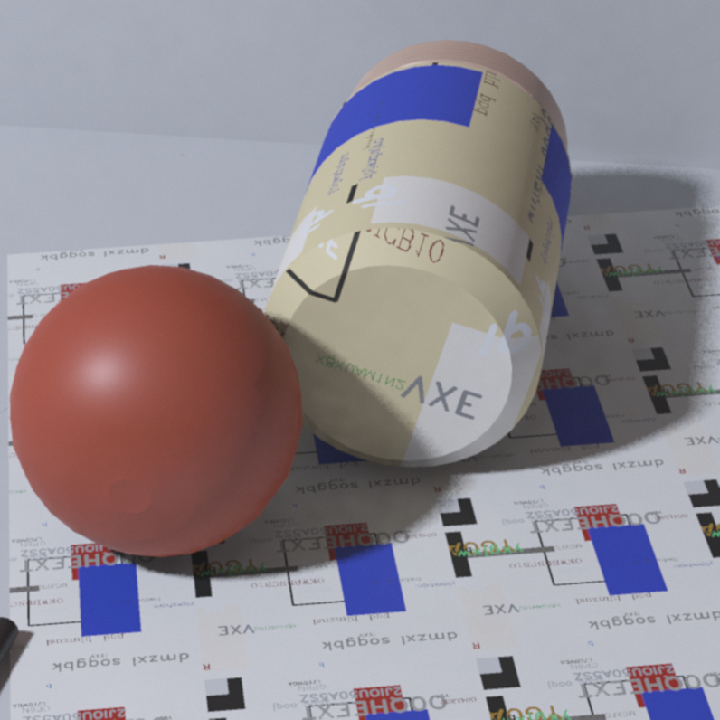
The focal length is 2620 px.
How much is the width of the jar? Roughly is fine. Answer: Approximately 0.06 m.
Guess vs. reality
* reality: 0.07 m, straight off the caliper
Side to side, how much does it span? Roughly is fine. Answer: 0.07 m.
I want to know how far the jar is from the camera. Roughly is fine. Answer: Approximately 0.64 m.
